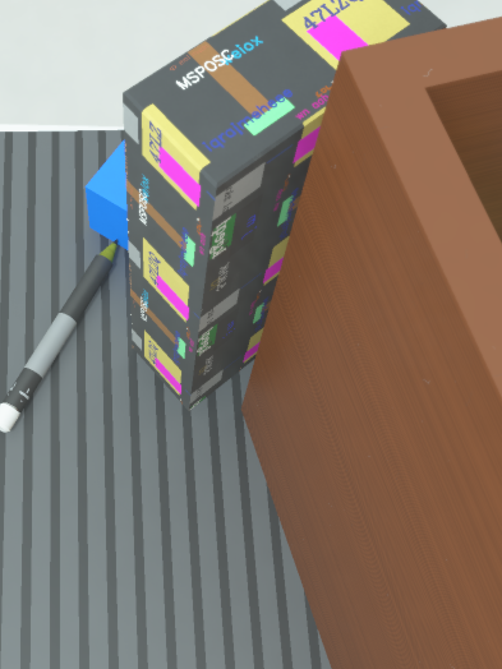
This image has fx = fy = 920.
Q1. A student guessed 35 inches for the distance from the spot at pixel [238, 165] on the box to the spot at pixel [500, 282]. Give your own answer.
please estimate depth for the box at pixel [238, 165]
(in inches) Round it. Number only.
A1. 9

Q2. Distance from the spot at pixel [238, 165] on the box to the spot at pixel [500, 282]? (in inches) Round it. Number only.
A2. 3

